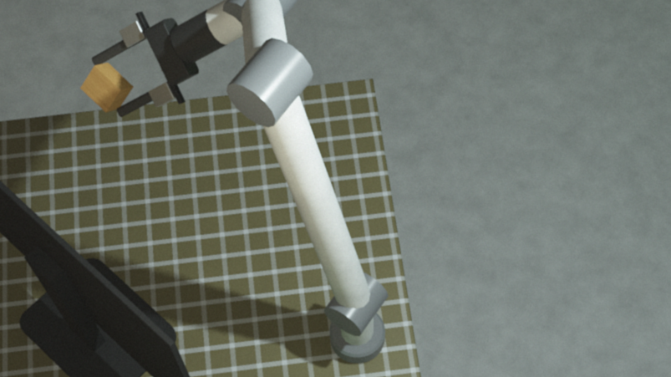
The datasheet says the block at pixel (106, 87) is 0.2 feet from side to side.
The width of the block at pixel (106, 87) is 0.2 feet.
